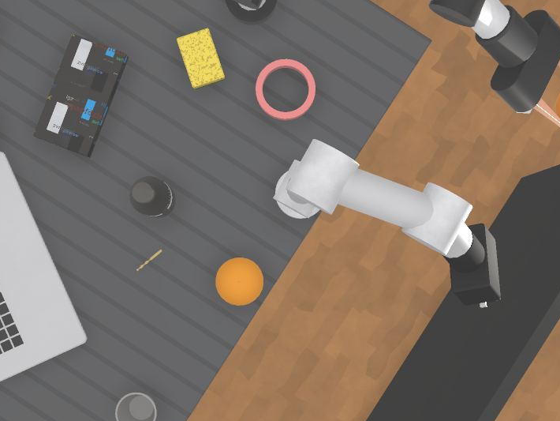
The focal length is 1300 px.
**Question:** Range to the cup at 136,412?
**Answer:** 7 ft

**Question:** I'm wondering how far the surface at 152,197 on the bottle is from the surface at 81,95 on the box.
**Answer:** 1 ft

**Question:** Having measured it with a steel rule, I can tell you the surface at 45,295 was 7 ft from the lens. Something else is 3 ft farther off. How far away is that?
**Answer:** 10 ft

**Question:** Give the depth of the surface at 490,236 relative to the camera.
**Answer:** 6 ft

